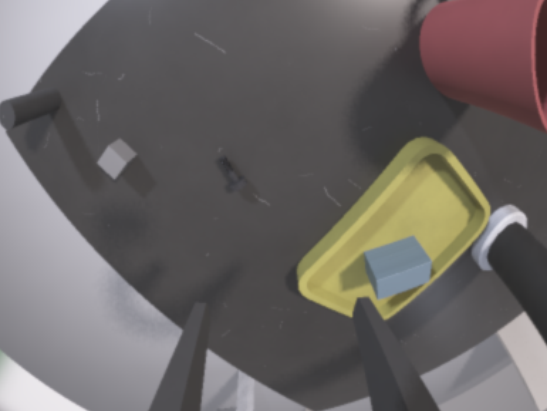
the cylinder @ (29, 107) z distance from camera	14.1 cm
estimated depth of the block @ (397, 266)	23.5 cm
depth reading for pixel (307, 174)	22.7 cm
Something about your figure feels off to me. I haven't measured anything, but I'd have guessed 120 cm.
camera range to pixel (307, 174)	22.7 cm
